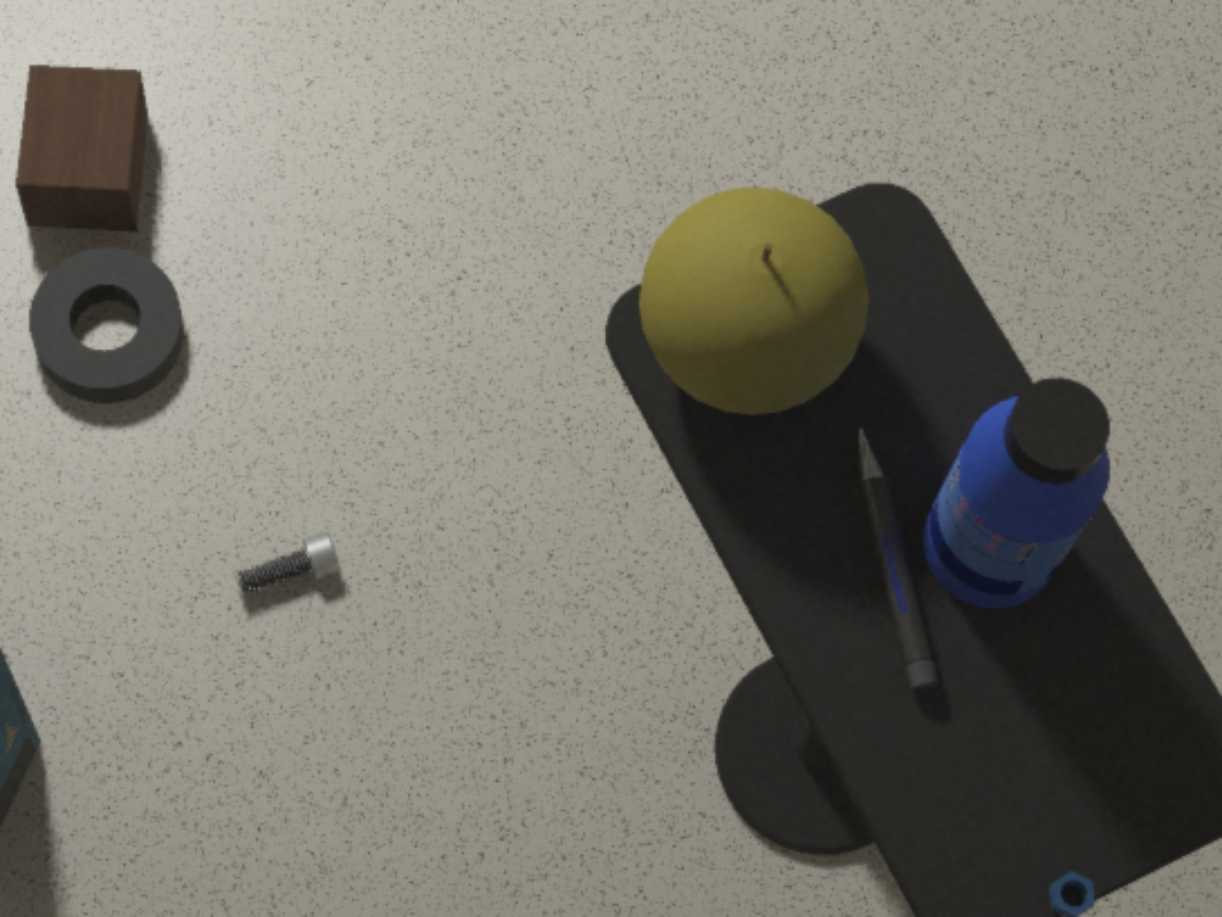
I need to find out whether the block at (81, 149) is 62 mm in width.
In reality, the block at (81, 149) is 54 mm wide.
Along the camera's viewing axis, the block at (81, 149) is 1344 mm out.
